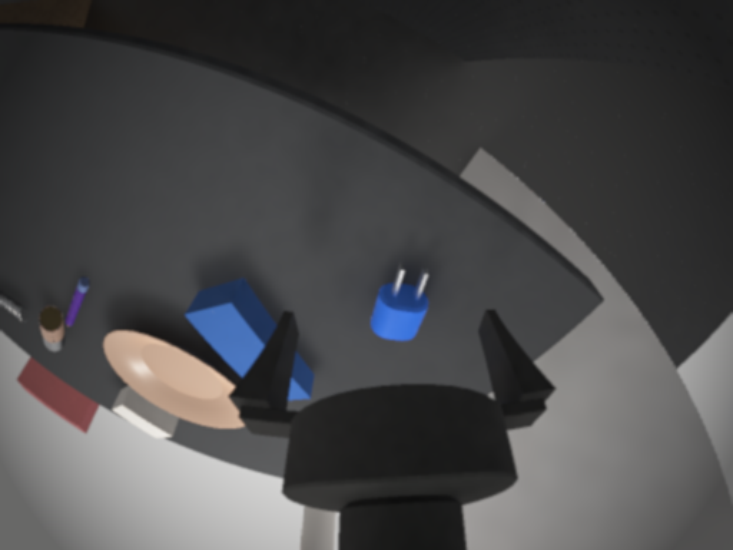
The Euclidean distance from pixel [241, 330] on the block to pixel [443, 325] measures 13 centimetres.
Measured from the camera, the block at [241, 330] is 17 centimetres away.
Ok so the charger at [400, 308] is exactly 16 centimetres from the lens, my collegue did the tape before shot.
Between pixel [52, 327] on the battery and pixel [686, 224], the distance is 253 centimetres.
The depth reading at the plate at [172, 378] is 26 centimetres.
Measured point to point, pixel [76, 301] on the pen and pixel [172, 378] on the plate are 13 centimetres apart.
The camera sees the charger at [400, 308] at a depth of 16 centimetres.
